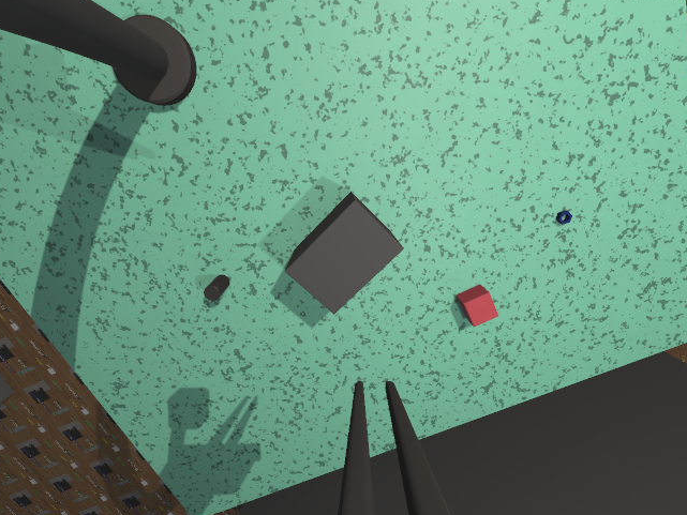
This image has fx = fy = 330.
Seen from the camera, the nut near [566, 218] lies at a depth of 456 mm.
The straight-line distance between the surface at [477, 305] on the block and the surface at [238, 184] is 364 mm.
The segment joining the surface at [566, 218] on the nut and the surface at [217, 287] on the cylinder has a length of 484 mm.
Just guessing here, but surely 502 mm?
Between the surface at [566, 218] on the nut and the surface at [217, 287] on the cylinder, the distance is 484 mm.
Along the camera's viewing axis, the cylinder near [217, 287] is 429 mm out.
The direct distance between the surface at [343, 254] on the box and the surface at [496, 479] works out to 529 mm.
